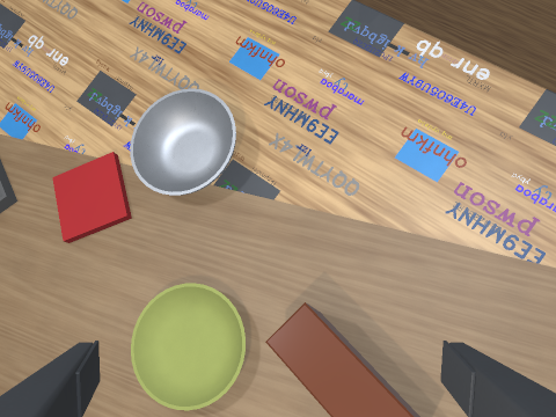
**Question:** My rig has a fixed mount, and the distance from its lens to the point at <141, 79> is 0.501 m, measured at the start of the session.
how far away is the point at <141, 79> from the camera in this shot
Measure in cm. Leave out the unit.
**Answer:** 50.1

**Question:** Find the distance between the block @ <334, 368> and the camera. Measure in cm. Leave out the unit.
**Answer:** 33.9

